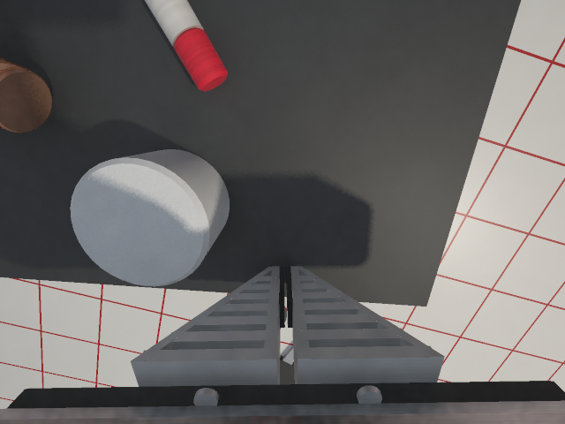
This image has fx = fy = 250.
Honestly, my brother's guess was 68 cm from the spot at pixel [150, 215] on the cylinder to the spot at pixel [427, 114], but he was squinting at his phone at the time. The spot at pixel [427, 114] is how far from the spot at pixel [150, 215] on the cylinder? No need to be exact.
10 cm
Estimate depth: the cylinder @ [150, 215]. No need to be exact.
7 cm
